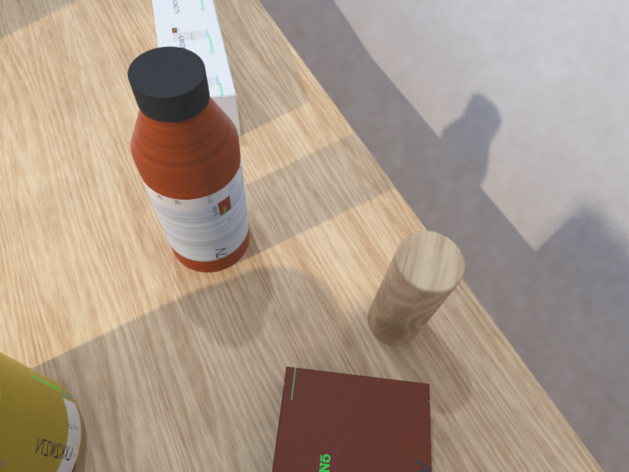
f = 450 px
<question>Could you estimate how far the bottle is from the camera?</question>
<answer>196 mm from the camera.</answer>
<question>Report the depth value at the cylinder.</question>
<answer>Estimated at 197 mm.</answer>
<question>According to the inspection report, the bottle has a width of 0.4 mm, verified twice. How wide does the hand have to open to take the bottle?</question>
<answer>I think there's been a mix-up: it looks like 48 mm, not 0.4 mm.</answer>
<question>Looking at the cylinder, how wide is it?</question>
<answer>It measures about 30 mm.</answer>
